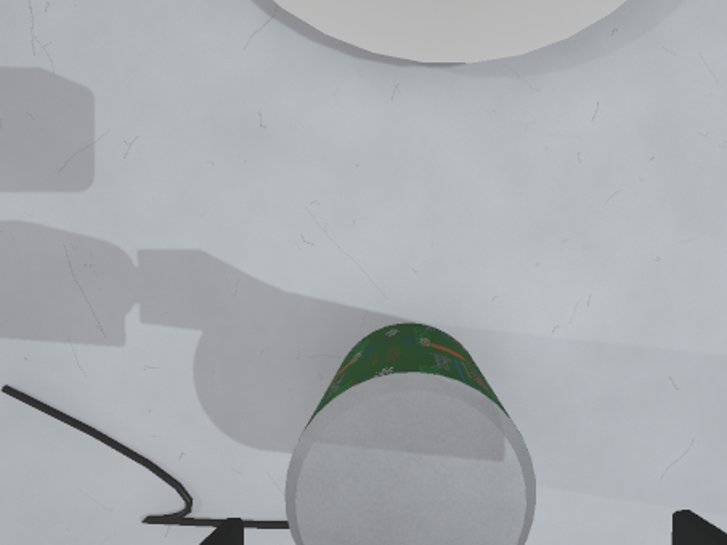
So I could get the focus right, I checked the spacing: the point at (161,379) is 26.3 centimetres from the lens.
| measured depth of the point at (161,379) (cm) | 26.3 |
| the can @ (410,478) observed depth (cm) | 14.1 |
